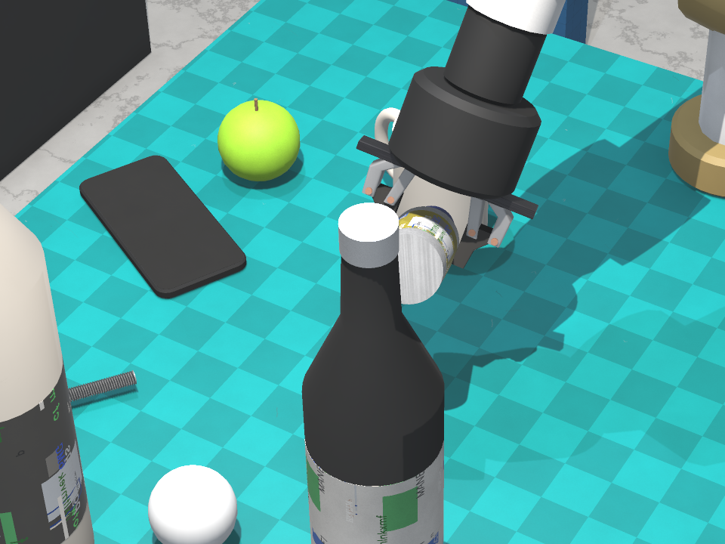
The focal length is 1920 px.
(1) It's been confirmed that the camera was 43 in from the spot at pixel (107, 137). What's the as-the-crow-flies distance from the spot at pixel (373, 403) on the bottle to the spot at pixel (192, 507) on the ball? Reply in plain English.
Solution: Measured point to point, the spot at pixel (373, 403) on the bottle and the spot at pixel (192, 507) on the ball are 5.8 in apart.
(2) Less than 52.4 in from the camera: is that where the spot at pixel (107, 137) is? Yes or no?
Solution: Yes
